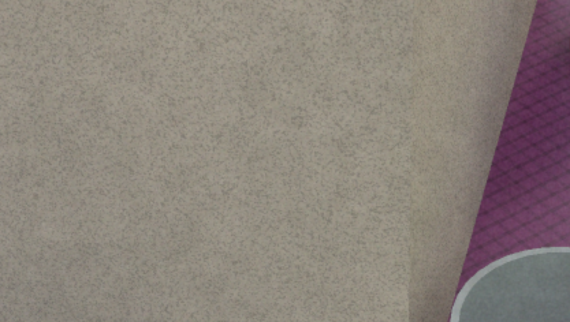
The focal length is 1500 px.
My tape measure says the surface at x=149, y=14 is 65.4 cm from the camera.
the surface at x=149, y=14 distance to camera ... 65.4 cm
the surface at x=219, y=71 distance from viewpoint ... 66.3 cm
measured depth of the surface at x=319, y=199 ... 69.3 cm
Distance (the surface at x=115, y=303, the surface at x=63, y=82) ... 13.8 cm
